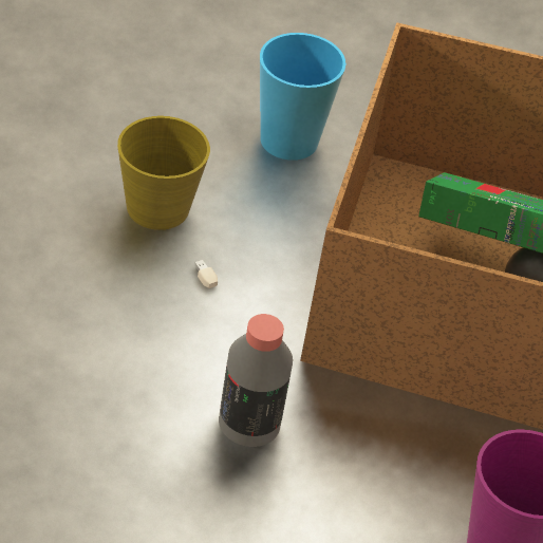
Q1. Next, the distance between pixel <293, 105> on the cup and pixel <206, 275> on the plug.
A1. The distance is about 0.2 m.

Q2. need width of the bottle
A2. Close to 0.05 m.

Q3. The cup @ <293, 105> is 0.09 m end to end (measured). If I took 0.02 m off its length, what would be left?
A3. That comes to 0.07 m.

